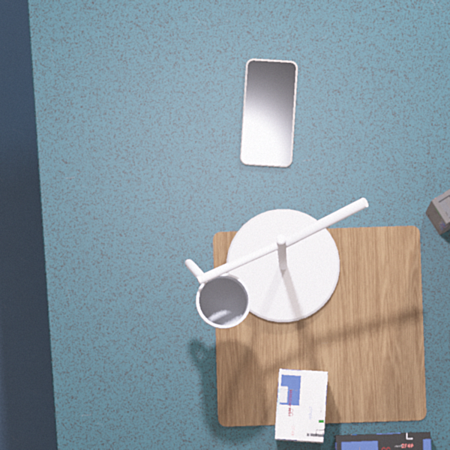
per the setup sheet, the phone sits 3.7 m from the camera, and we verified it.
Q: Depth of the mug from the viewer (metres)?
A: 3.44
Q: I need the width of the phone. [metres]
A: 0.07
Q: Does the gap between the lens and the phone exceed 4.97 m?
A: No
